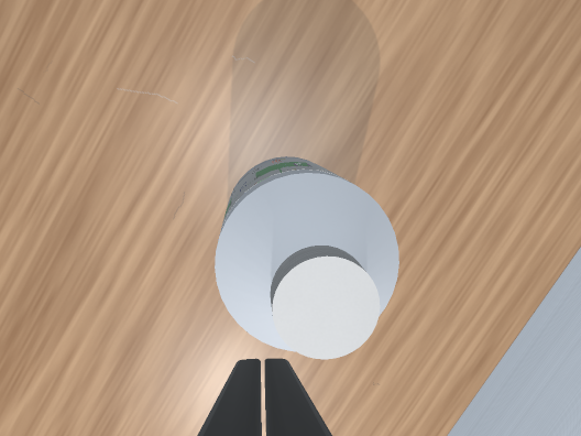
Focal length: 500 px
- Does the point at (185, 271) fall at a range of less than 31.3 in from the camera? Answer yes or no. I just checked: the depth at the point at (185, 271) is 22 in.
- Yes
